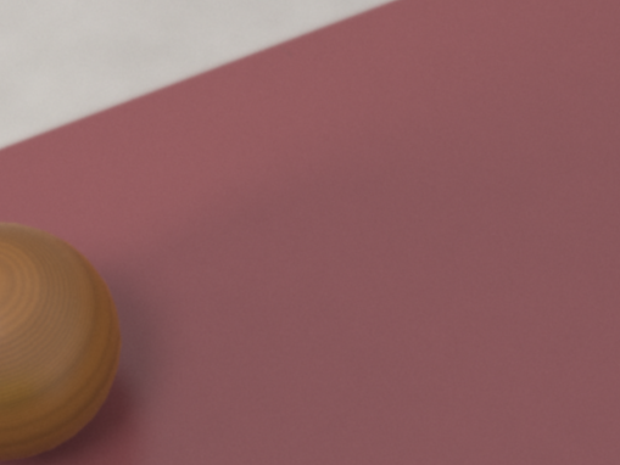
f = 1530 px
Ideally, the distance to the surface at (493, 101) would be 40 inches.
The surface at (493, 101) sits 12.9 inches from the camera.
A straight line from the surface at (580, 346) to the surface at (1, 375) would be 4.4 inches long.
